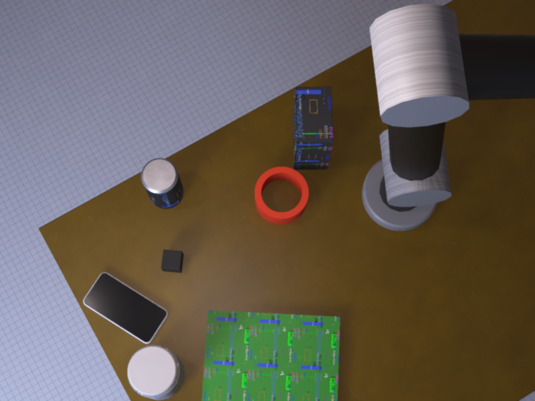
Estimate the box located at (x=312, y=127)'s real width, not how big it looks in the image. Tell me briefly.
Close to 0.07 m.
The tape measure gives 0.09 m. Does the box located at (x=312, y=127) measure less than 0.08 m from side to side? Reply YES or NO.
NO
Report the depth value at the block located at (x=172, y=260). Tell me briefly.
Depth: 2.16 m.
